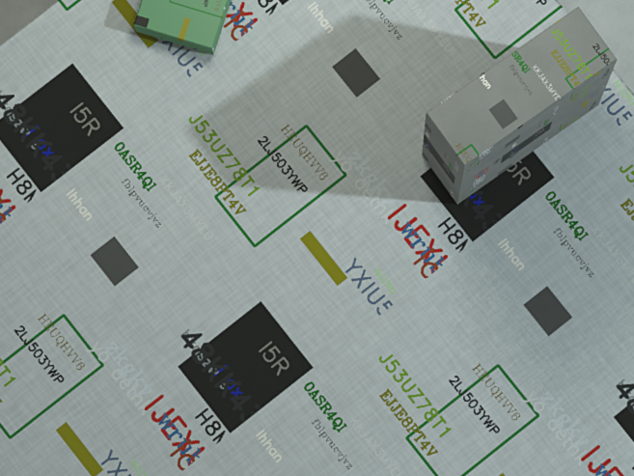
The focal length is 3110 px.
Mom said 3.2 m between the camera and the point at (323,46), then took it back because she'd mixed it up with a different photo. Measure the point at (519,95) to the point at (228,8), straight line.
0.34 m
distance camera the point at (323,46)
2.7 m
